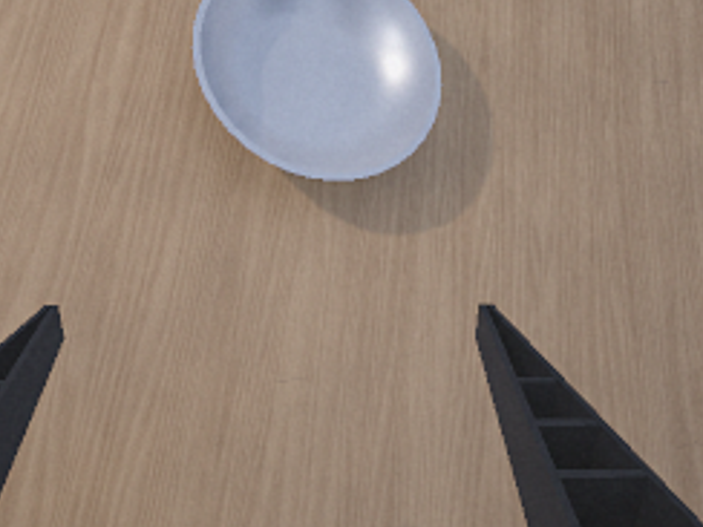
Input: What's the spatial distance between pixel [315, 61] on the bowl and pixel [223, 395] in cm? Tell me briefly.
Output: It's about 14.6 centimetres.
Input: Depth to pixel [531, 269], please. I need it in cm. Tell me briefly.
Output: Around 32.8 centimetres.
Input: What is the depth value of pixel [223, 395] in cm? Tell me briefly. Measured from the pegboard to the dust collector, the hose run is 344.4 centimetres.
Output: About 26.8 centimetres.
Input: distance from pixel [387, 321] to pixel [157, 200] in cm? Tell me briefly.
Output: They're about 10.5 centimetres apart.
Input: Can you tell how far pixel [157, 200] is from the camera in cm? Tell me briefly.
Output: 27.3 centimetres, roughly.
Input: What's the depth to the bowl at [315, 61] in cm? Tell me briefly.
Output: Estimated at 30.7 centimetres.
